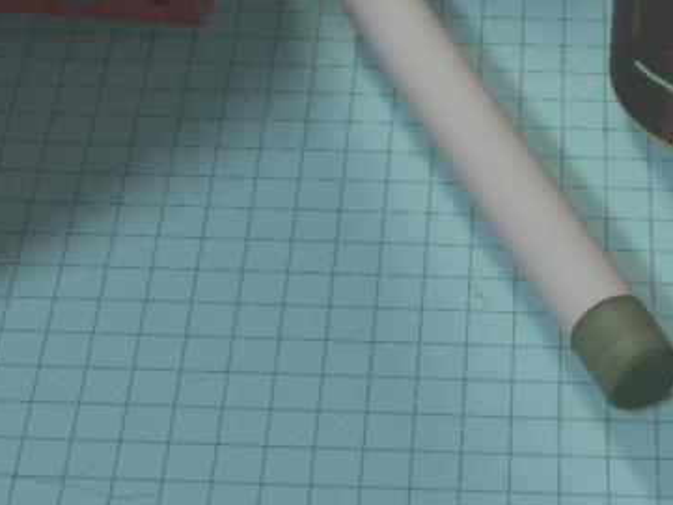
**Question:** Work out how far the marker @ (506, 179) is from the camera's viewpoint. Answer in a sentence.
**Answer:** The camera is 41.8 centimetres from the marker @ (506, 179).

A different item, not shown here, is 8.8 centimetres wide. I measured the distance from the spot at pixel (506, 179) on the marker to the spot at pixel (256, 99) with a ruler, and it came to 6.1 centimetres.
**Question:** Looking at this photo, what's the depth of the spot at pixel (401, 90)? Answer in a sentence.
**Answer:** It's 44.5 centimetres away.

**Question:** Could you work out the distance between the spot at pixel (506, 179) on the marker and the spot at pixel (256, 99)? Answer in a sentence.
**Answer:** It comes to 6.1 centimetres.

